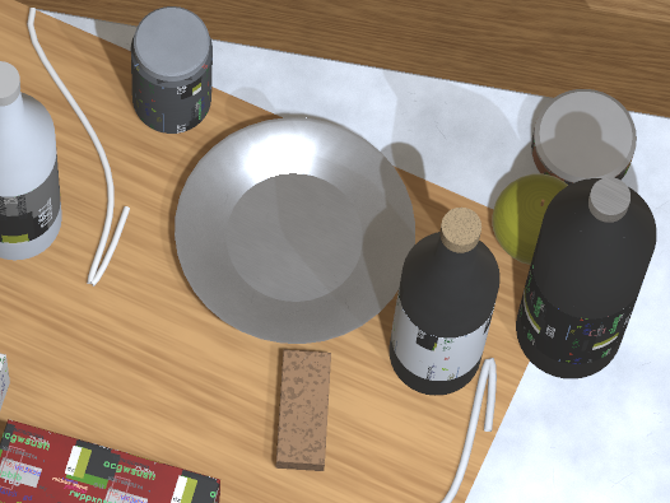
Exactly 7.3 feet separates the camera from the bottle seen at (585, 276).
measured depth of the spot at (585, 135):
8 feet.
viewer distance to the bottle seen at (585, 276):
7.3 feet.
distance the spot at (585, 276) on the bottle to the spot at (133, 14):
2.8 feet.
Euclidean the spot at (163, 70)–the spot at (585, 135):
0.9 feet.
